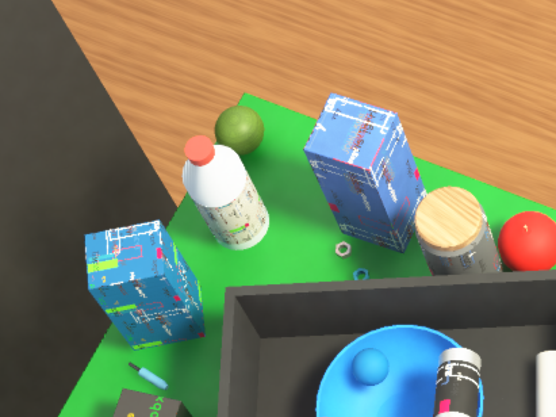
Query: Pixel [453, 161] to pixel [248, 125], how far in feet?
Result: About 2.8 ft
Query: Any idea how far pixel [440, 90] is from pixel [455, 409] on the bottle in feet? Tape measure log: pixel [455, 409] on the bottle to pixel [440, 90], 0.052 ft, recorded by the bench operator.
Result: It looks closer to 3.9 ft, so I'd double-check that 0.052 ft.
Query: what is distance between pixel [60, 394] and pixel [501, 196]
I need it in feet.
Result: About 2.8 ft
